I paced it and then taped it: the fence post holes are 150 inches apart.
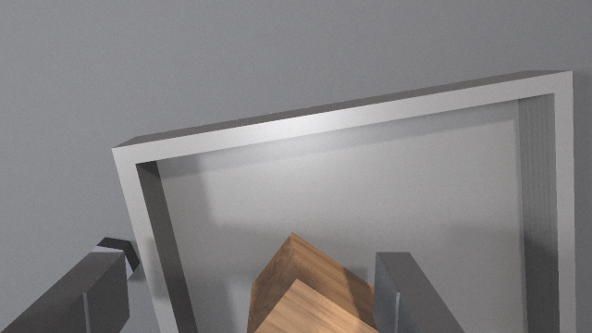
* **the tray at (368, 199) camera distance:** 6.2 inches
